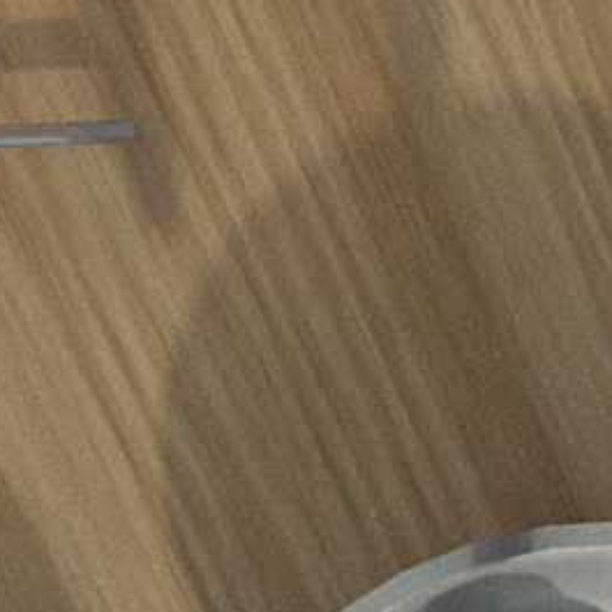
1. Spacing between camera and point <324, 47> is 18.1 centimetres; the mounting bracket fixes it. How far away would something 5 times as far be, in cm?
90.5
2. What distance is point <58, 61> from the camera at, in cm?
18.7
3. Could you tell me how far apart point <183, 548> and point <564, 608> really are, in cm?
8.5
